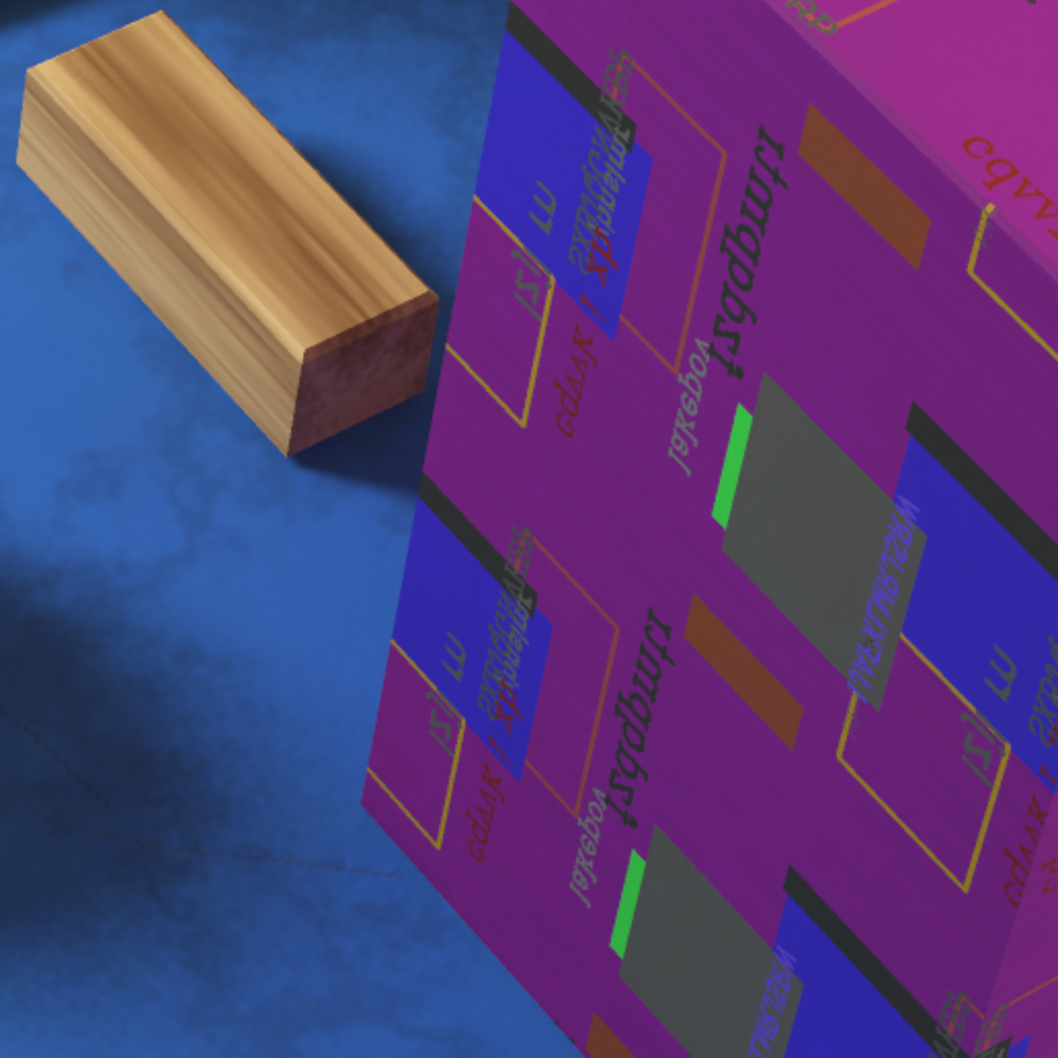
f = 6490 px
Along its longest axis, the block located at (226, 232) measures 0.064 meters.
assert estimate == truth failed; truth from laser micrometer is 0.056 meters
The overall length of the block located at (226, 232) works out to 0.056 meters.
